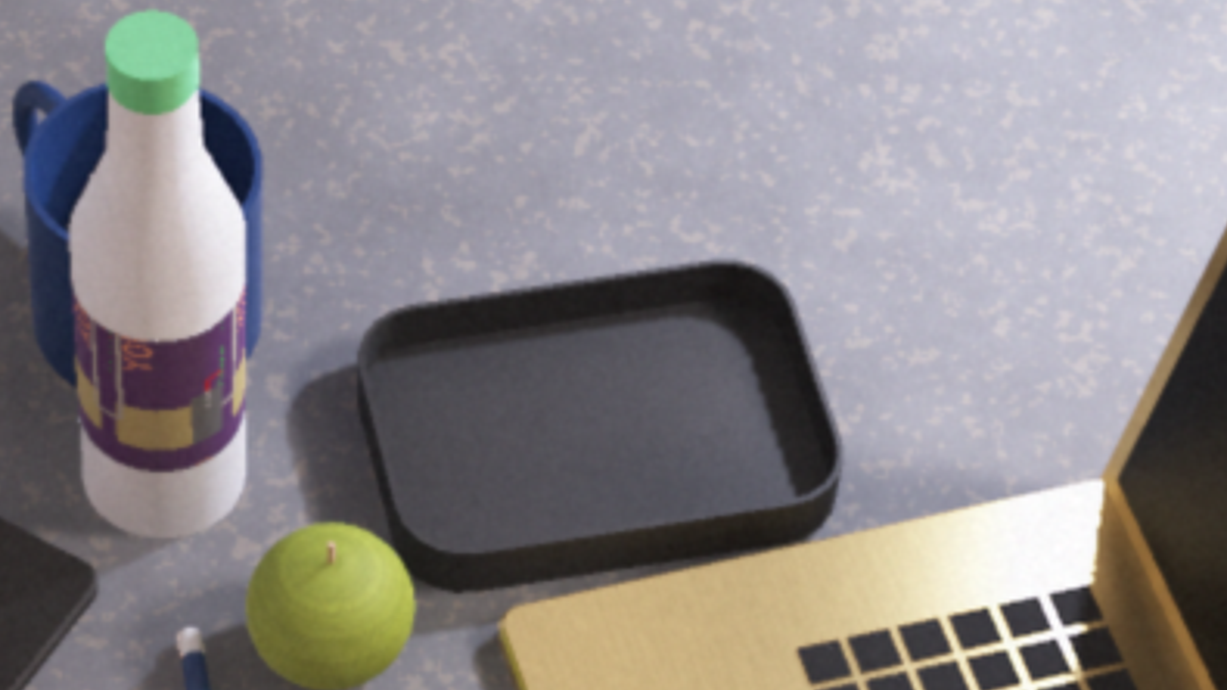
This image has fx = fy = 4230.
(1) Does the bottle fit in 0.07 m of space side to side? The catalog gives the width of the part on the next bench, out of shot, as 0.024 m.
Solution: Yes.
